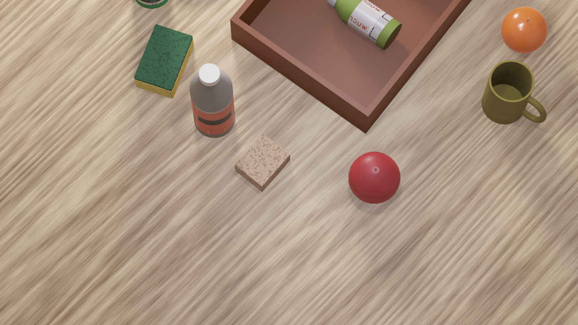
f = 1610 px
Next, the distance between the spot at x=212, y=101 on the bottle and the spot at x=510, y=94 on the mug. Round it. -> approx. 0.5 m
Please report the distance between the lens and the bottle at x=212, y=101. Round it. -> approx. 2.3 m
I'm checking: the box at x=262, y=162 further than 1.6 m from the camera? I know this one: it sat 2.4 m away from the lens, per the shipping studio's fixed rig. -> yes
